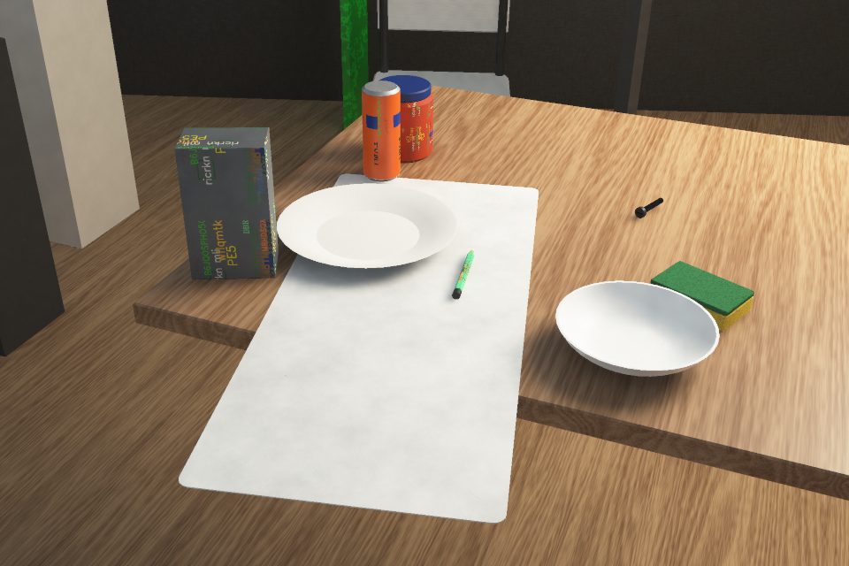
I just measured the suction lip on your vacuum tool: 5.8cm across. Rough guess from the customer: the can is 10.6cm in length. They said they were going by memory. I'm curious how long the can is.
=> Approximately 14cm.
